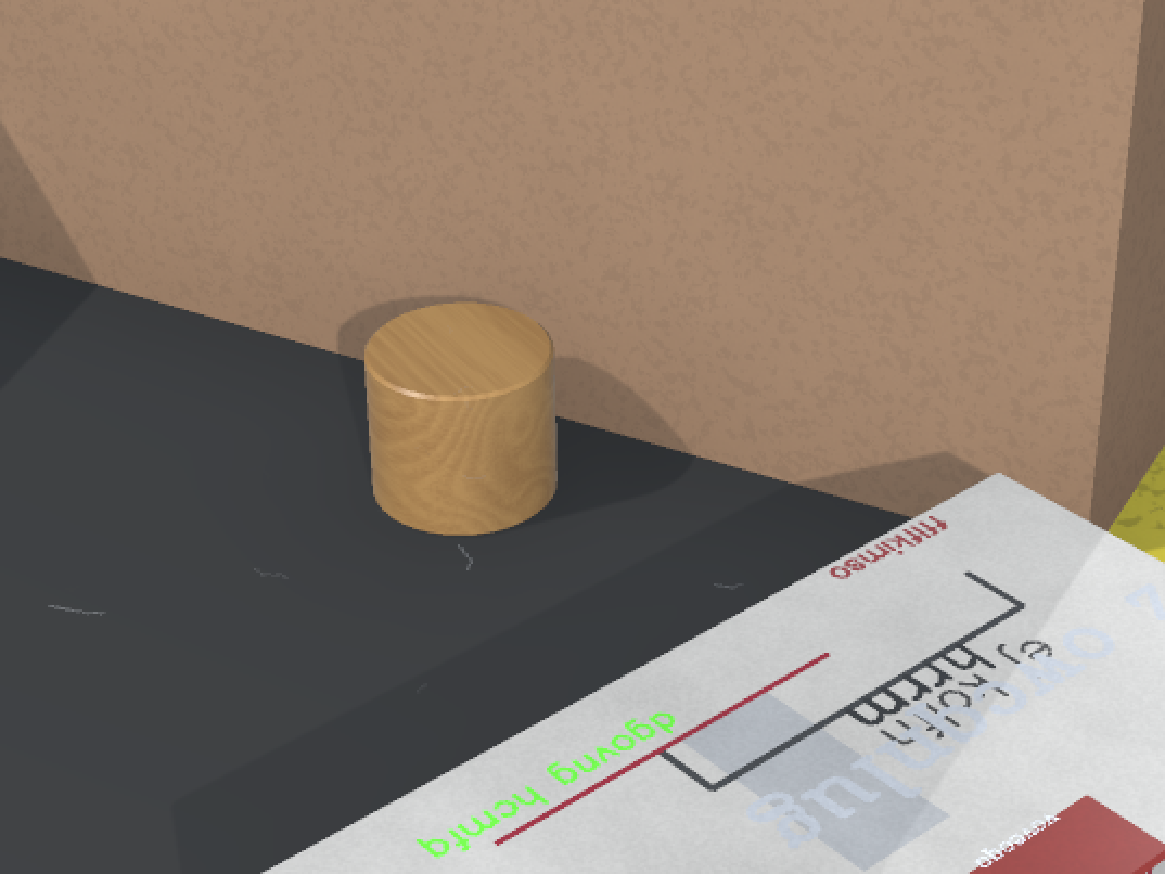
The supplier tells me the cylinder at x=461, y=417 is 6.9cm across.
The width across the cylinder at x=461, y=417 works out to 6.9cm.
